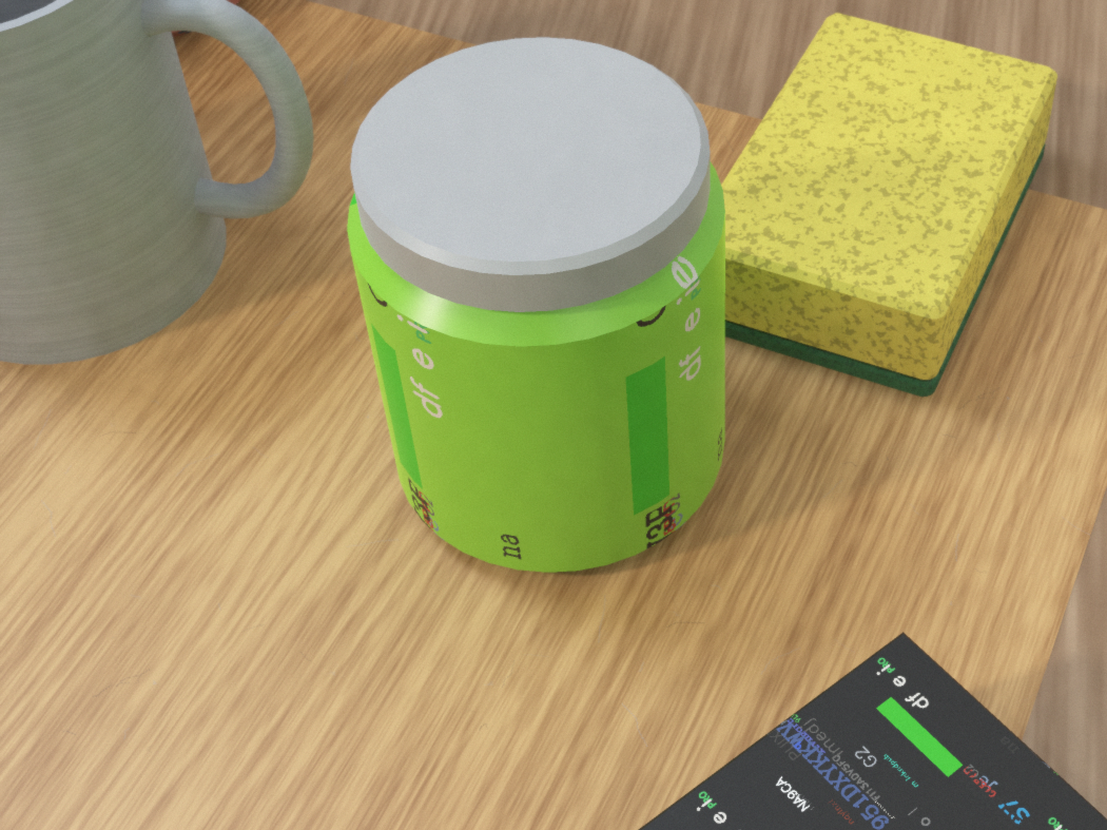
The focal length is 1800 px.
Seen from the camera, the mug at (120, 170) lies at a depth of 470 millimeters.
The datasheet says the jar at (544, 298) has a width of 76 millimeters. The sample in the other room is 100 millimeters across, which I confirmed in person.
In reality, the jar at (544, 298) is 76 millimeters wide.
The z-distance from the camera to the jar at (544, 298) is 348 millimeters.
